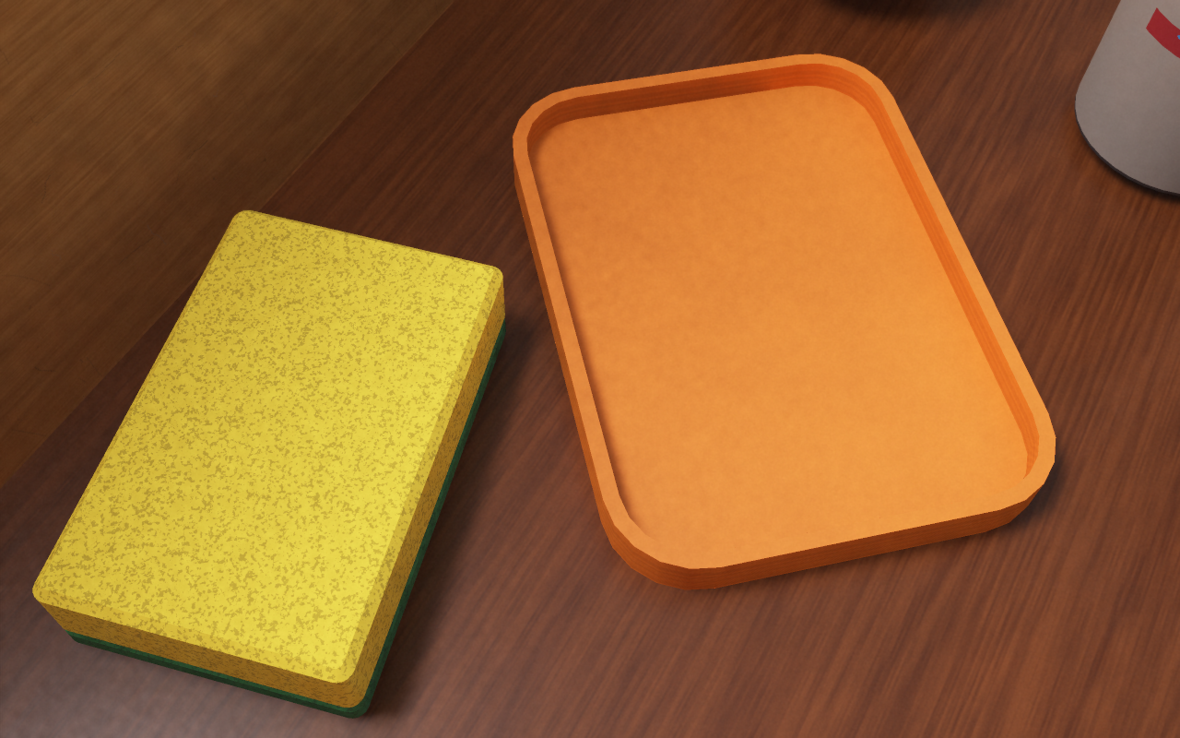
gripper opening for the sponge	0.068 metres
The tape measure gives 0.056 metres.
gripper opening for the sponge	0.056 metres
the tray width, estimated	0.086 metres
